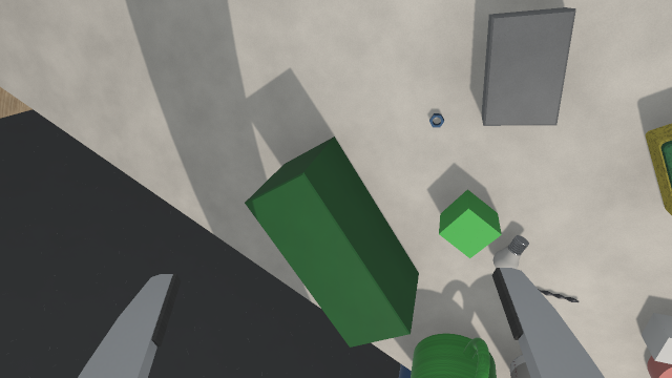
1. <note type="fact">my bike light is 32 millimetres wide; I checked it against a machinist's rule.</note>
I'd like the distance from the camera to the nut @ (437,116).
It's about 284 millimetres away.
